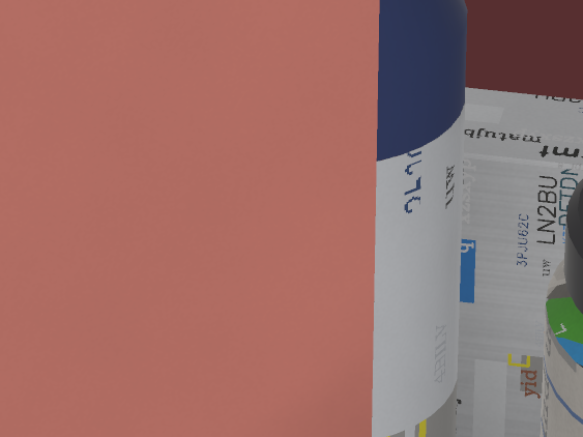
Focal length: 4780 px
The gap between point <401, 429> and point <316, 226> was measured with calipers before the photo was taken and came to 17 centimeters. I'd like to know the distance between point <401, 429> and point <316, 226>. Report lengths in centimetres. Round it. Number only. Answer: 17
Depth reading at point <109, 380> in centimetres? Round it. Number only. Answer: 77
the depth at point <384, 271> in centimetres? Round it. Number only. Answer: 91
